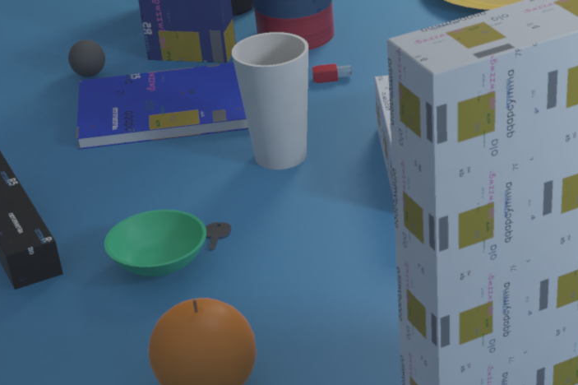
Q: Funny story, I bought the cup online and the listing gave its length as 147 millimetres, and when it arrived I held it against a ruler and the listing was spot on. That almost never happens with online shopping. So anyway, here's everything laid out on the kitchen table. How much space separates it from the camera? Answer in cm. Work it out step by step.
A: Real size ≈ 14.7 cm (your figure)
Endpoints: (270, 33), (270, 168)
Size in the image = 168 - 33 = 135 px
Focal length ≈ 1310 px
Distance = focal length · real size / size in the image = 1310 · 14.7 / 135 = 142.6 cm
